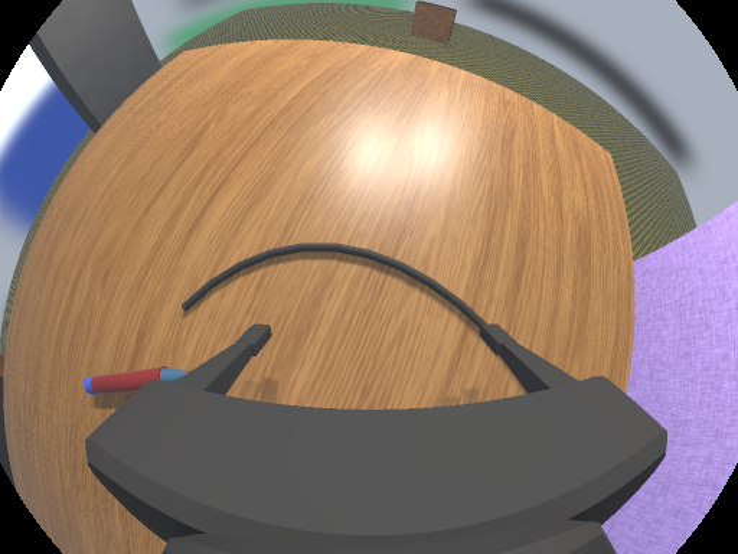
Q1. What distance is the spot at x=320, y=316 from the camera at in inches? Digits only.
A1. 5.9

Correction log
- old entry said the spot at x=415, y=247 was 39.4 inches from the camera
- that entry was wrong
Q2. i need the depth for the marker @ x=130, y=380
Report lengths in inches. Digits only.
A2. 4.4

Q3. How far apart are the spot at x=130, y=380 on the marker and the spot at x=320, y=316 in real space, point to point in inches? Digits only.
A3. 5.8

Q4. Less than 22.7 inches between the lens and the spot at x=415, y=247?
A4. yes

